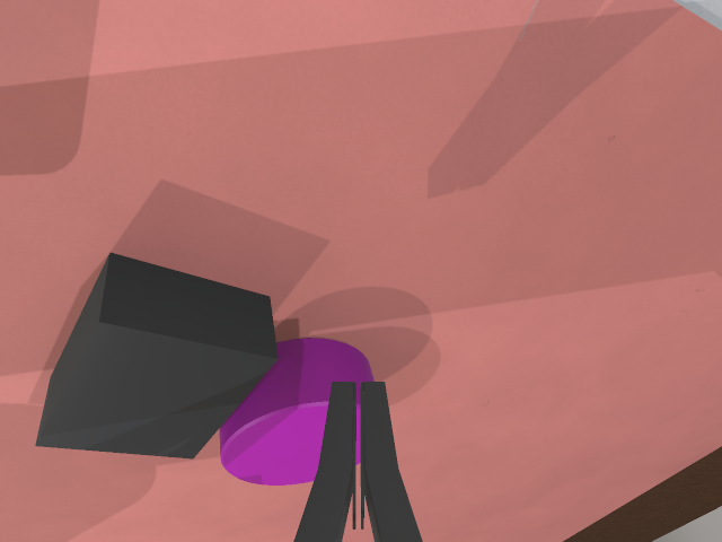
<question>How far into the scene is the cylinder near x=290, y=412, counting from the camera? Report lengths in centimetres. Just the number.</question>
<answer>15</answer>
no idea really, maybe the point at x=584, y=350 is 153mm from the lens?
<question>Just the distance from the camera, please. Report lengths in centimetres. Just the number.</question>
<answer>21.4</answer>
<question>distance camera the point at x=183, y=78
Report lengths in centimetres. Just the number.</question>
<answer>10.1</answer>
